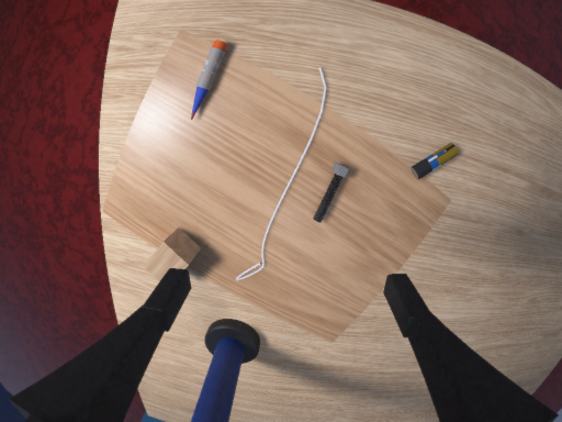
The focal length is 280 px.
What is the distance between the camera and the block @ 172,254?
31.7 cm
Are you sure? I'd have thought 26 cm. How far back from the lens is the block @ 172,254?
31.7 cm
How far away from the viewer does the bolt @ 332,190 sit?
31.7 cm
